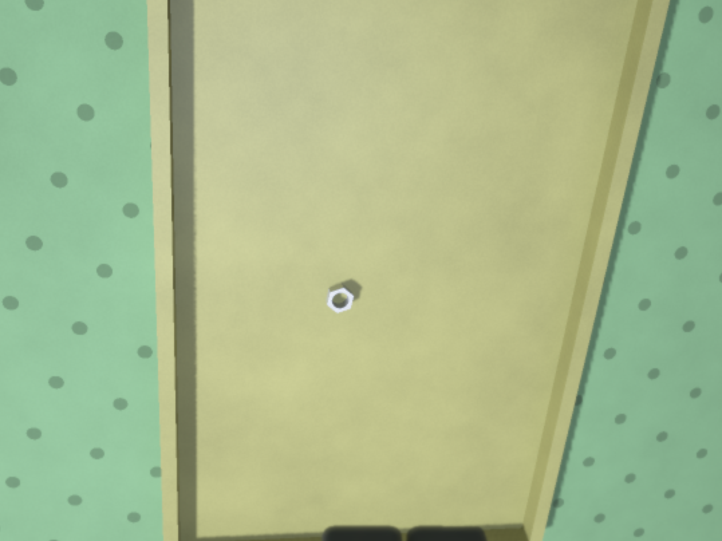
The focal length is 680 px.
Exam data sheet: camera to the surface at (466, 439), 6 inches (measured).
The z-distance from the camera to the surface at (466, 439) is 6 inches.
